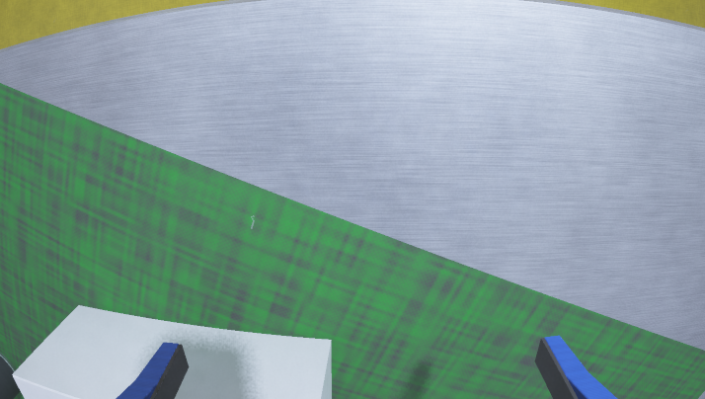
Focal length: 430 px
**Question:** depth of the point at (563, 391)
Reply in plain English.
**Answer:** Around 0.094 m.

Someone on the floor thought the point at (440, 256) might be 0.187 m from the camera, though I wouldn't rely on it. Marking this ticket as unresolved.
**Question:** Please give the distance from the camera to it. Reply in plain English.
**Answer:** Depth: 0.192 m.

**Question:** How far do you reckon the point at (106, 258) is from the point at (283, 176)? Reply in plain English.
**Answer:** That's roughly 0.117 m.

